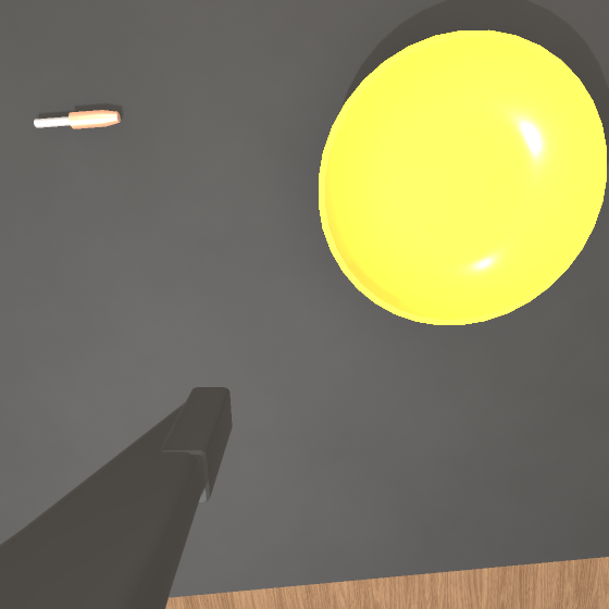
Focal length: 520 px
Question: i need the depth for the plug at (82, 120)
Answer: 25 cm

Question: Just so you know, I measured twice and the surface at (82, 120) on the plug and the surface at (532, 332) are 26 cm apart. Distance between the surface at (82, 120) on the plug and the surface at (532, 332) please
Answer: 26 cm

